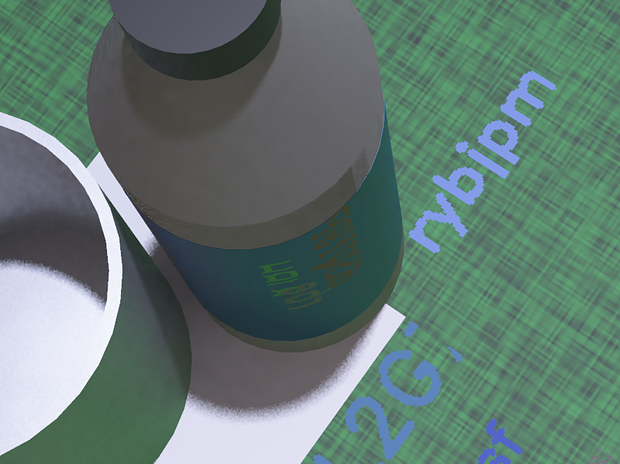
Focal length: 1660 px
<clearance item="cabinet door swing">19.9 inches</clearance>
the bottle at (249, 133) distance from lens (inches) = 12.5
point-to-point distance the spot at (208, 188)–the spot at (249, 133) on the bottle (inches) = 0.7
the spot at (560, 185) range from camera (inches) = 18.1
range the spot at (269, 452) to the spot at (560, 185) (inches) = 4.3
